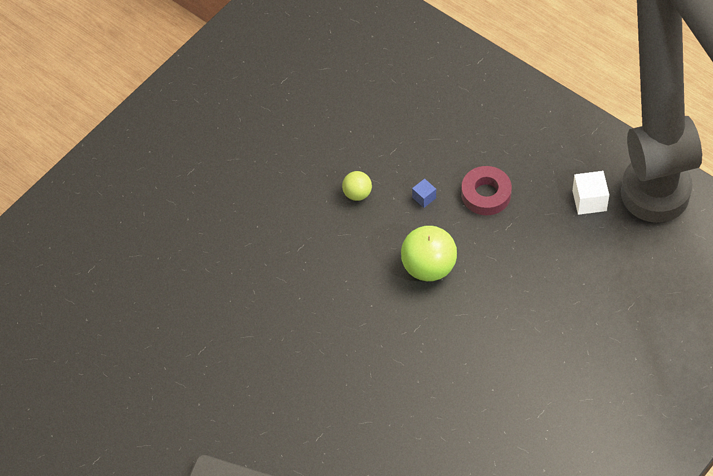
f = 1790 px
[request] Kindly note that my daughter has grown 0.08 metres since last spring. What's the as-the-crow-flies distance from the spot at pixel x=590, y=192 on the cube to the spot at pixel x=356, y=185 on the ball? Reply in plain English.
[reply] The Euclidean distance from the spot at pixel x=590, y=192 on the cube to the spot at pixel x=356, y=185 on the ball measures 0.31 metres.
